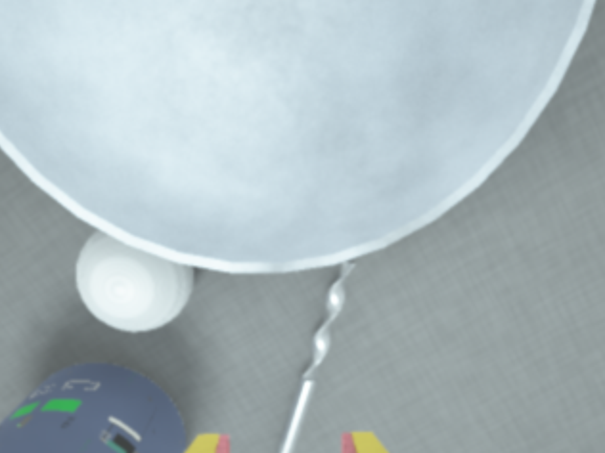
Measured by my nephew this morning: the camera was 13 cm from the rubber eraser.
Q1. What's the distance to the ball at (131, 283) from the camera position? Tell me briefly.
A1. The distance from the camera to the ball at (131, 283) is 18.6 cm.

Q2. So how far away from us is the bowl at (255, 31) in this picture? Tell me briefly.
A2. Along the camera's viewing axis, the bowl at (255, 31) is 21.1 cm out.

